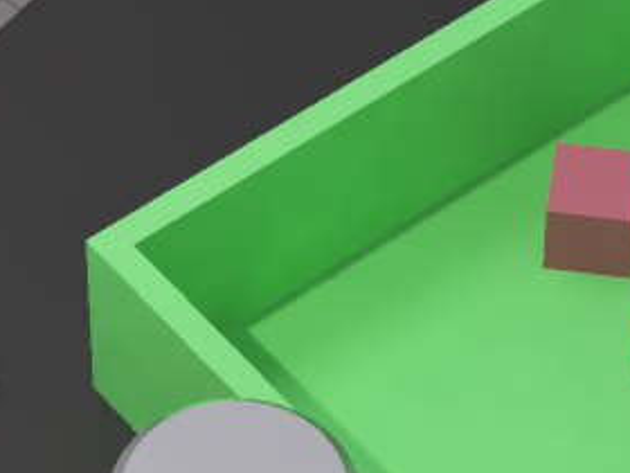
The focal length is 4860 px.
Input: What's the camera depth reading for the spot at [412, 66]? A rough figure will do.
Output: Approx. 5 feet.
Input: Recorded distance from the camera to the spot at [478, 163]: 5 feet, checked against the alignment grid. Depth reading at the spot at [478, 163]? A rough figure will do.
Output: 5 feet.
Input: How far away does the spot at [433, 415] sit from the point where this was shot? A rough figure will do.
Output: Approx. 5 feet.
